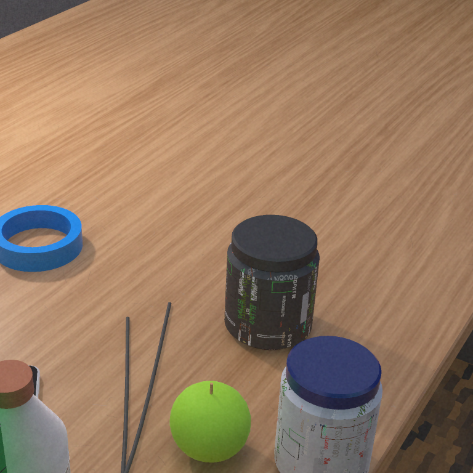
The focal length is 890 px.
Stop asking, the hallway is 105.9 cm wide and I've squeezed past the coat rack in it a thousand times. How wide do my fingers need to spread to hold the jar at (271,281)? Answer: about 8.2 cm
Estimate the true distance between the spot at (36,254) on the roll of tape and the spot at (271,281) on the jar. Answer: about 27.3 cm
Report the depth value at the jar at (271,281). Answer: about 78.9 cm
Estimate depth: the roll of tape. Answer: about 93.8 cm
